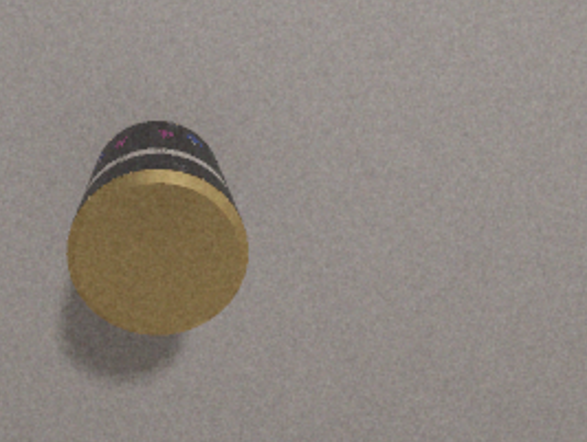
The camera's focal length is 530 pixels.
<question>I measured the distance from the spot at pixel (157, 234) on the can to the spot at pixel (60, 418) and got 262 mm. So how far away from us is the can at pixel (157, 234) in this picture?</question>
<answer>~234 mm</answer>
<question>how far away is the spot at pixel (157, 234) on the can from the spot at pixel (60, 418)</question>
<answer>262 mm</answer>
